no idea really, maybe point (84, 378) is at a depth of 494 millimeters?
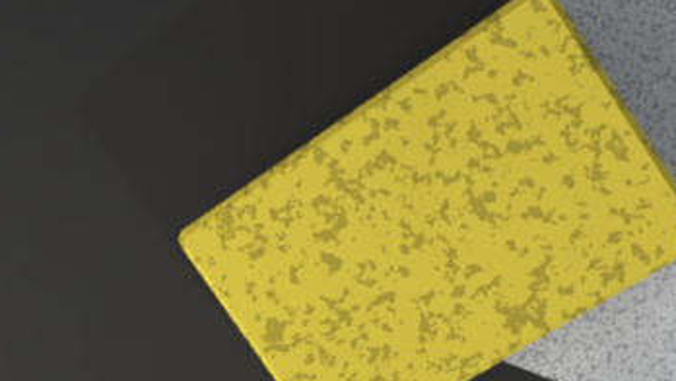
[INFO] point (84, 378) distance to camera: 272 millimeters
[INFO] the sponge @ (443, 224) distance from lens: 207 millimeters
